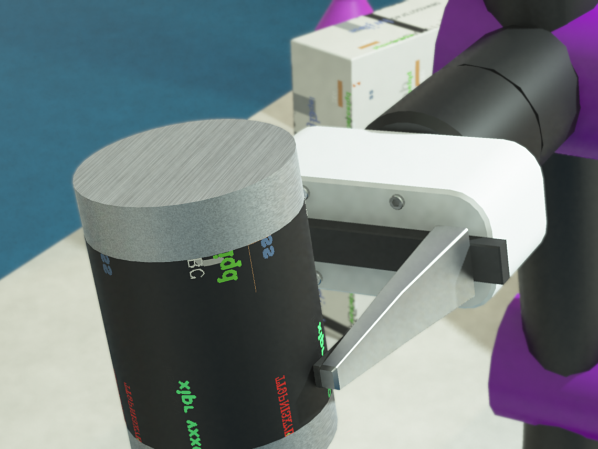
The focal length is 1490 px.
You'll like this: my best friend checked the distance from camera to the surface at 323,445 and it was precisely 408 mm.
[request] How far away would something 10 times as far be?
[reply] 4080 mm
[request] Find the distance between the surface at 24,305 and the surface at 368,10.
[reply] 421 mm
